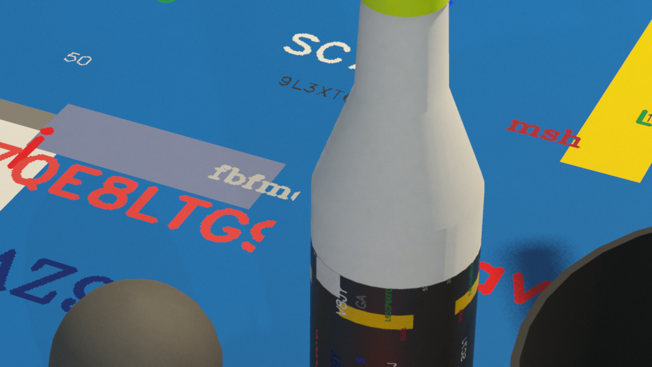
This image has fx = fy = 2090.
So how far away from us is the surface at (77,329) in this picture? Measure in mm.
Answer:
roughly 782 mm
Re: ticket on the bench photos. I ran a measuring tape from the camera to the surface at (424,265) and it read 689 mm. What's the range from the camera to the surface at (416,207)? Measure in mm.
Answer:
roughly 678 mm
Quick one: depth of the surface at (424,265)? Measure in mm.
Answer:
689 mm
